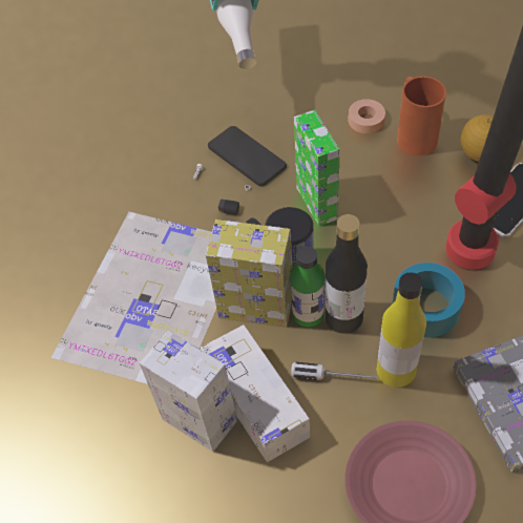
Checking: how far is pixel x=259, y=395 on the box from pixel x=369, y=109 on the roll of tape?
25.1 in
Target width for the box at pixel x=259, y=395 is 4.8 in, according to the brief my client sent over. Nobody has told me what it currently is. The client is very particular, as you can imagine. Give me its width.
3 in
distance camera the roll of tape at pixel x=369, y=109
57.7 in
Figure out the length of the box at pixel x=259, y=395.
7.5 in
